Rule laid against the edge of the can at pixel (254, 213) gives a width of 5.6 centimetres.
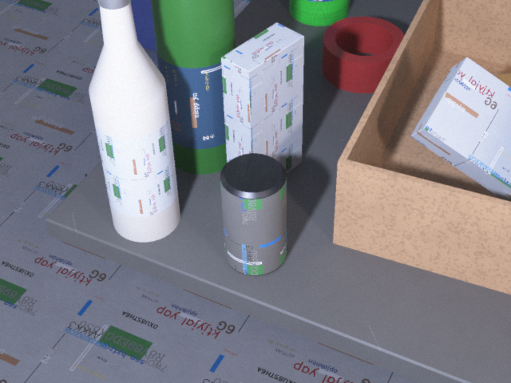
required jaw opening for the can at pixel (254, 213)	5.6 centimetres
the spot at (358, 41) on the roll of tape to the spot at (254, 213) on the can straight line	38.4 centimetres
